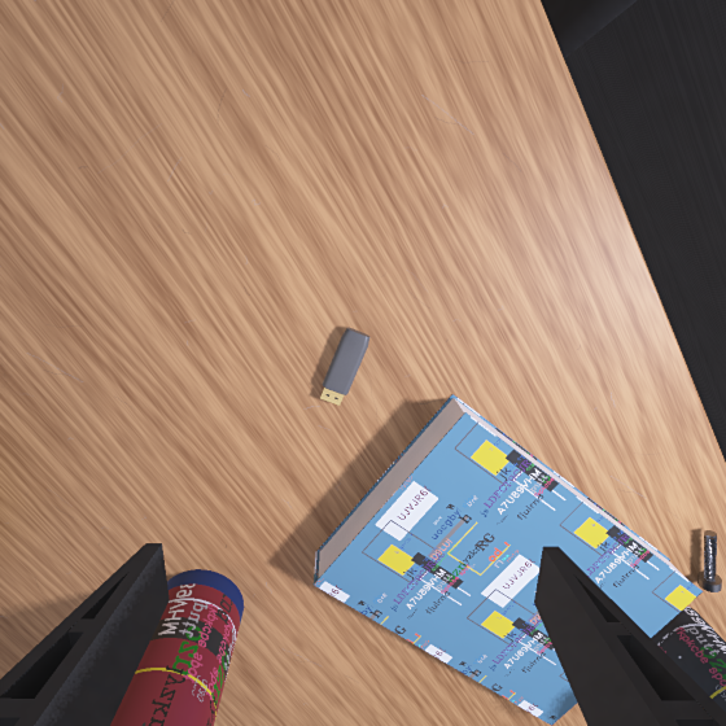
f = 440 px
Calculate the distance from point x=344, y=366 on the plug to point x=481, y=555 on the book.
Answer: Approximately 6.3 in
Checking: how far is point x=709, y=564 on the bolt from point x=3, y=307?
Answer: Approximately 21 in
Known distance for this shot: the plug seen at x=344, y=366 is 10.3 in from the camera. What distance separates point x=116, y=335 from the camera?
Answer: Approximately 10.2 in
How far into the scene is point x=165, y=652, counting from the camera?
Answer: Approximately 9.6 in
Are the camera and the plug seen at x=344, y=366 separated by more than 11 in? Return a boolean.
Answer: False
